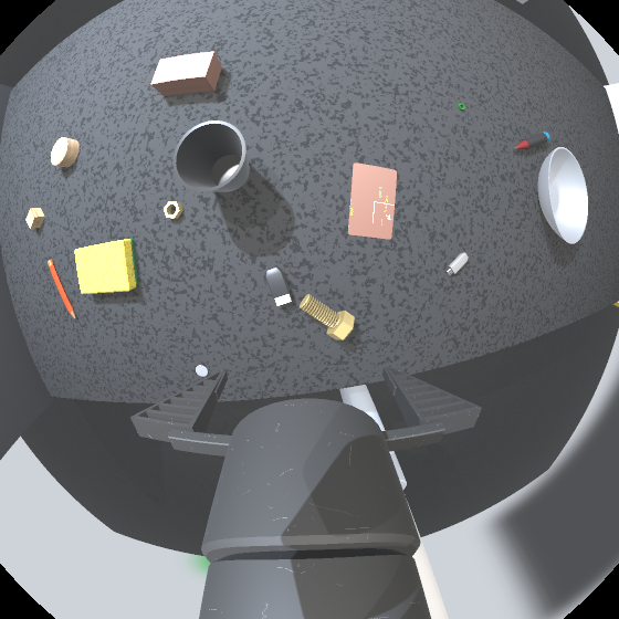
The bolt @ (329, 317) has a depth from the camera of 28.1 centimeters.
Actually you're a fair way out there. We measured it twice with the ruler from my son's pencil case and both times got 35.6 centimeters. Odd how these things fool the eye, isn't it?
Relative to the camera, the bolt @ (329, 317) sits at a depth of 35.6 centimeters.
